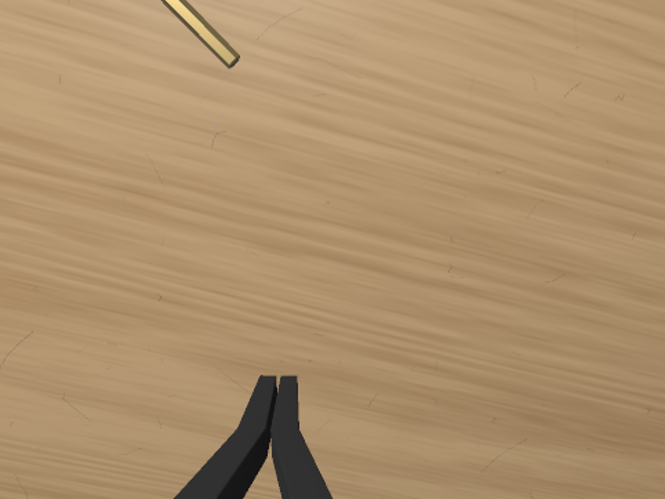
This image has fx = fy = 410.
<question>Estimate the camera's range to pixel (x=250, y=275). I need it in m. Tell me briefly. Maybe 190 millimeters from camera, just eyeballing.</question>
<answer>0.166 metres, roughly.</answer>
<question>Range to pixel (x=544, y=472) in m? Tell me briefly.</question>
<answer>0.202 metres from the camera.</answer>
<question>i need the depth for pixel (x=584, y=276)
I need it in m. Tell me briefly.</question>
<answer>Close to 0.166 metres.</answer>
